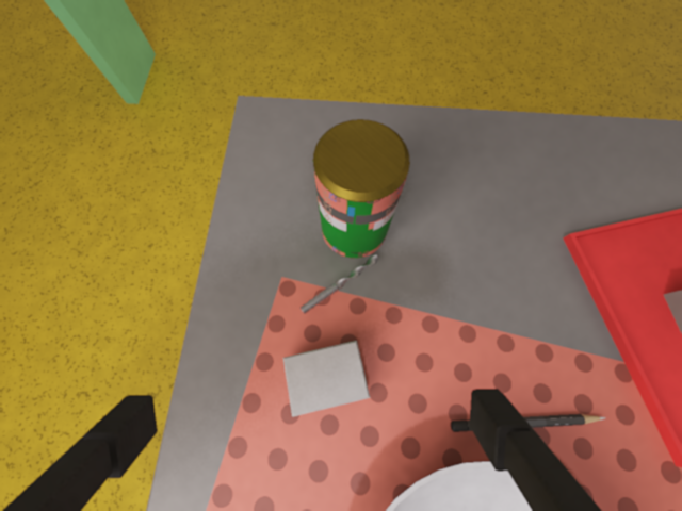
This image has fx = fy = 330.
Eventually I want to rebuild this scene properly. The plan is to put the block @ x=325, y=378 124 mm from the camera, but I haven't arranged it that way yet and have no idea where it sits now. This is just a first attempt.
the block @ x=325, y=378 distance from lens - 255 mm
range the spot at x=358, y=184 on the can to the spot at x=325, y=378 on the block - 151 mm
